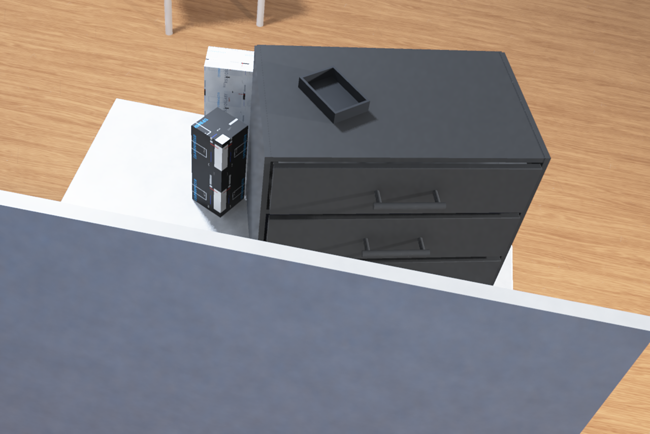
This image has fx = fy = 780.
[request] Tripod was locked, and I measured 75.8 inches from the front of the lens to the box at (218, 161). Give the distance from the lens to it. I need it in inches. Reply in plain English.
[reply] The box at (218, 161) has a depth from the camera of 75.8 inches.
